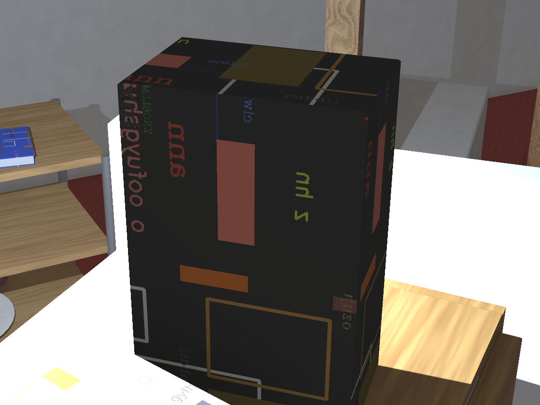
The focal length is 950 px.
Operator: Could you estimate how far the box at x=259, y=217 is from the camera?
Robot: approximately 353 millimeters
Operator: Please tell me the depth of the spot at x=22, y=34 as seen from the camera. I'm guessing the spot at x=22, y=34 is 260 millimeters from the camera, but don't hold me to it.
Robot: approximately 3006 millimeters
